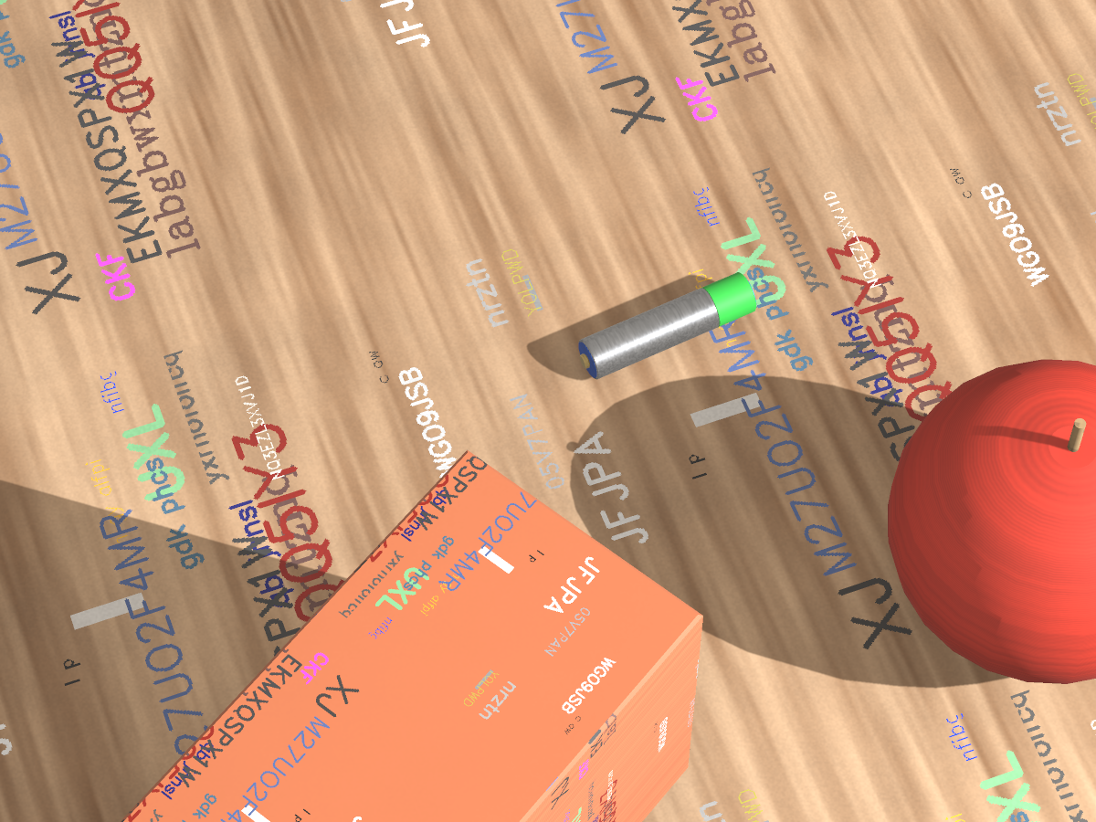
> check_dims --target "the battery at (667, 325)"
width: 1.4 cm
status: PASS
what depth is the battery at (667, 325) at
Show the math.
Actual size ≈ 1.4 cm (from the question)
Edges: (658, 306), (675, 345)
Size in the image = √((675 − 658)² + (345 − 306)²) = 43 px
Focal length ≈ 3100 px
Depth = focal length × actual size ÷ size in the image = 3100 × 1.4 ÷ 43 = 100.9 cm
